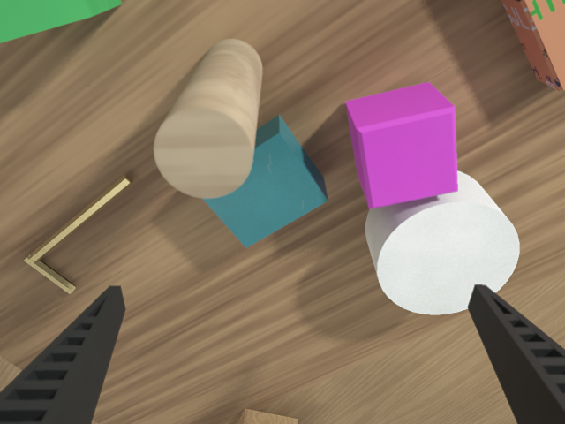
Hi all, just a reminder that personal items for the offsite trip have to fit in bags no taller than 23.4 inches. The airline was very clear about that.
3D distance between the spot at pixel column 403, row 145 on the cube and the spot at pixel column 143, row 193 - 4.2 inches.
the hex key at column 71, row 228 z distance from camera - 7.7 inches.
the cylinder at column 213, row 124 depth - 3.8 inches.
